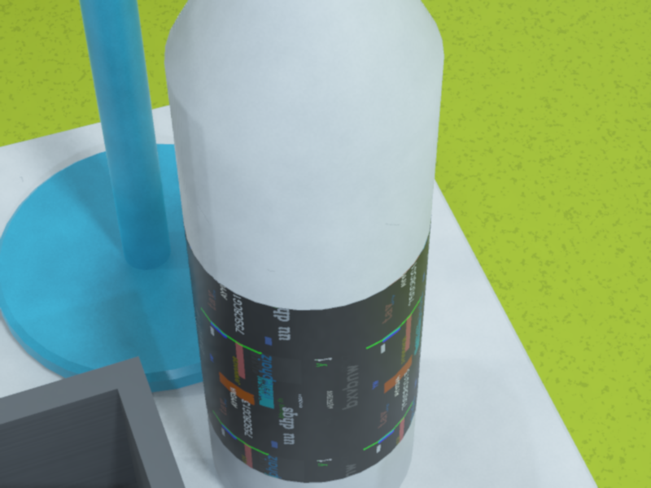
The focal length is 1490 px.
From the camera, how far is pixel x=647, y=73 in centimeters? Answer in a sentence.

The depth is 213.1 cm.

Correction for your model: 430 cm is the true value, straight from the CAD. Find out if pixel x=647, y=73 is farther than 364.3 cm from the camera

Yes.

